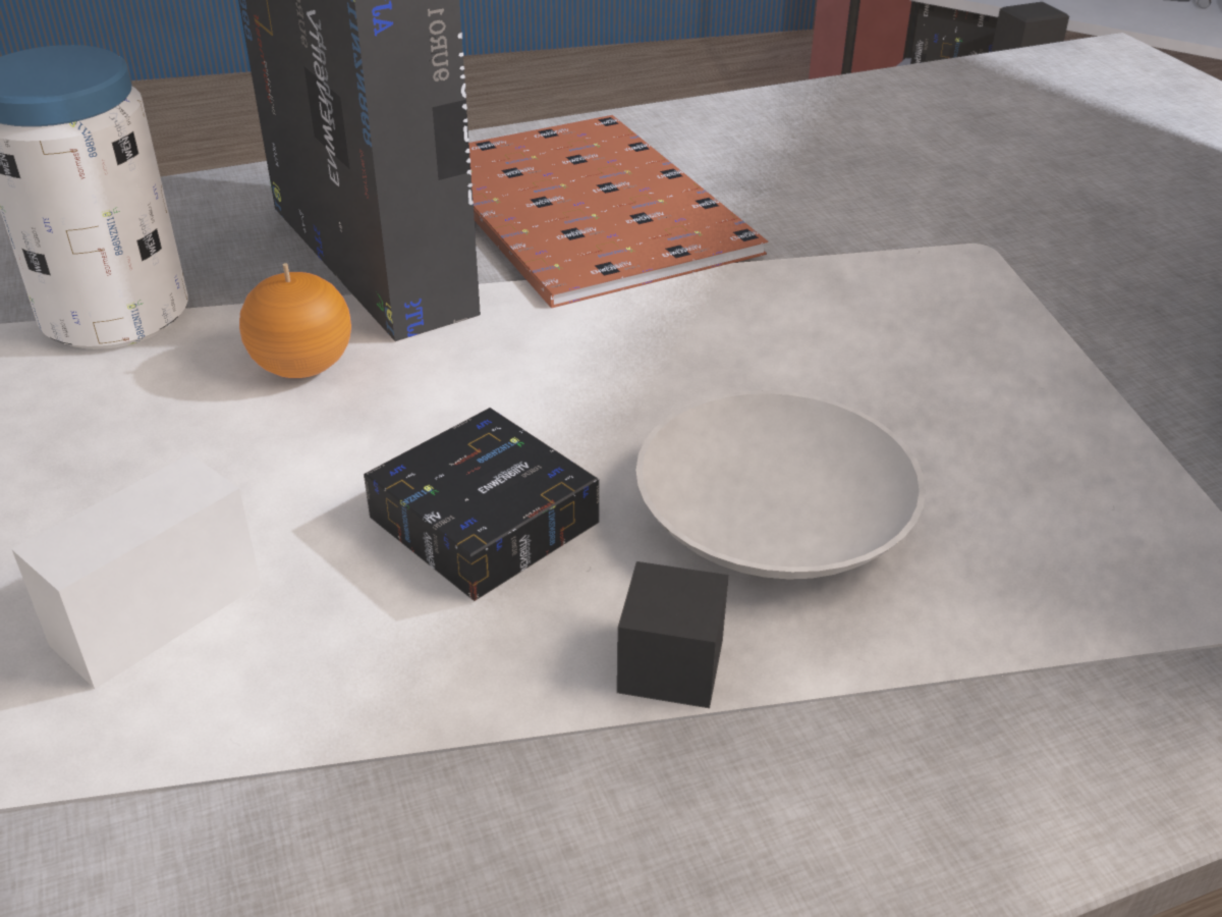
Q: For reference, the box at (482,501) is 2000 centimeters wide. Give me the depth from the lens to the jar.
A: Approx. 65.5 centimeters
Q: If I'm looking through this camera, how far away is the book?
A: Approx. 83.3 centimeters
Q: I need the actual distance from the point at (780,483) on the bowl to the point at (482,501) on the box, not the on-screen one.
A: Approx. 15.2 centimeters
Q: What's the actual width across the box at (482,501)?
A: That 2000 centimeters doesn't fit this picture. I'd estimate 8.3 centimeters.
